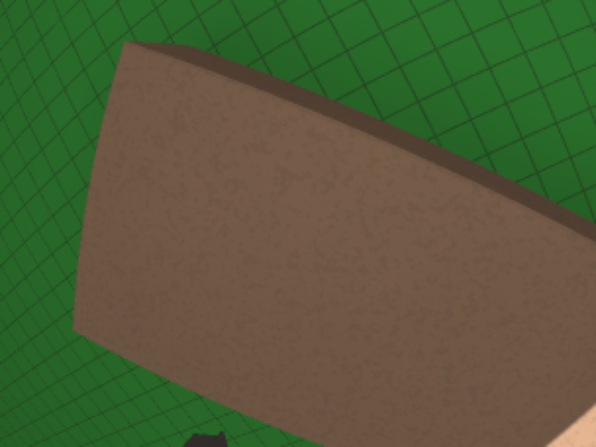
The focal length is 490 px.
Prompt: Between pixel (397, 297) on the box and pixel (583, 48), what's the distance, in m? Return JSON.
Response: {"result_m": 0.085}

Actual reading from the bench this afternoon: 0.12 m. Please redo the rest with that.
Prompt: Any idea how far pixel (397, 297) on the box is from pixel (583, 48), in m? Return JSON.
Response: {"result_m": 0.12}

